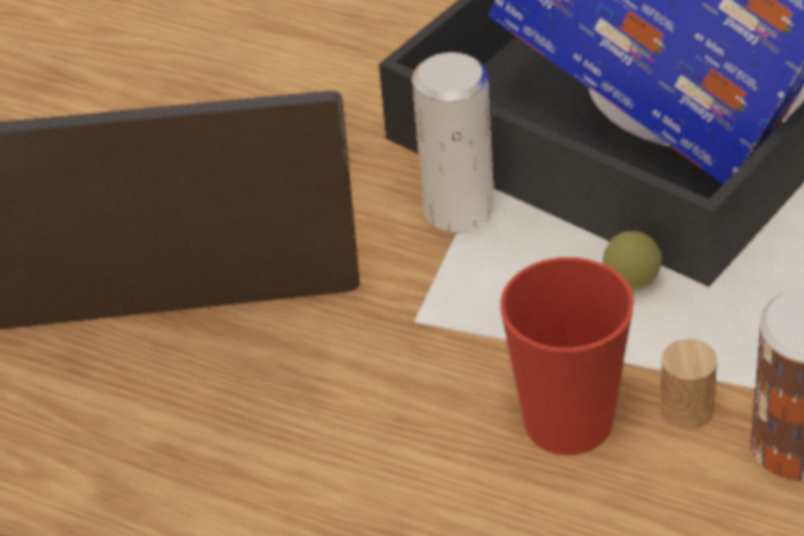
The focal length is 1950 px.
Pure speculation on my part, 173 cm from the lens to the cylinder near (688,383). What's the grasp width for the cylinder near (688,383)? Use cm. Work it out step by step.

Depth ~ 129.2 cm
Edge pixels: (661, 384), (716, 384)
Size in pixels = 716 - 661 = 55 px
Physical size = depth * size in pixels / focal length = 129.2 * 55 / 1950 = 3.6 cm
